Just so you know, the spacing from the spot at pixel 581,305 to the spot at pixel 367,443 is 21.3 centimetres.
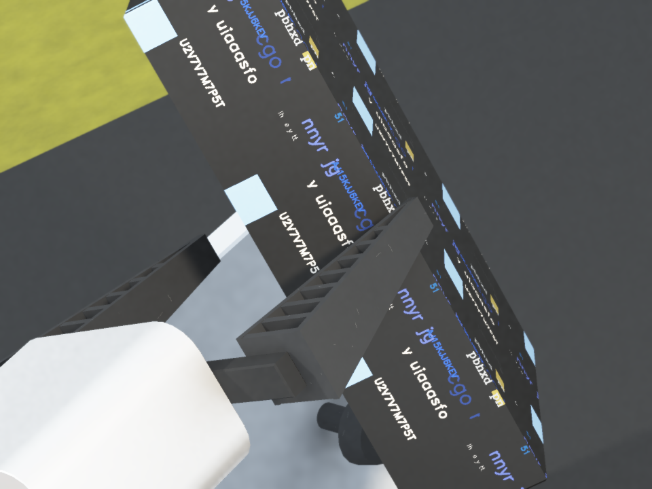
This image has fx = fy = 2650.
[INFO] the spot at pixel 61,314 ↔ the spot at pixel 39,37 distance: 238 centimetres
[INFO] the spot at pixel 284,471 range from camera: 94.8 centimetres
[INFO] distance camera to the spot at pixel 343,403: 96.5 centimetres
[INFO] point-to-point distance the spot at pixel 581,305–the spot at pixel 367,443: 21.3 centimetres
